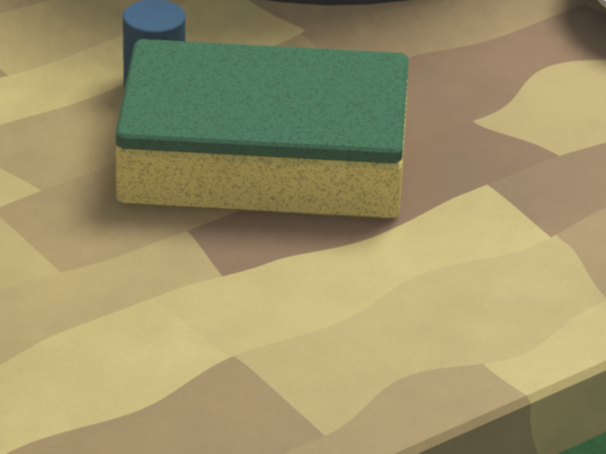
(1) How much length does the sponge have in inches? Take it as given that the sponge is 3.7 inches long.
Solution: 3.7 inches
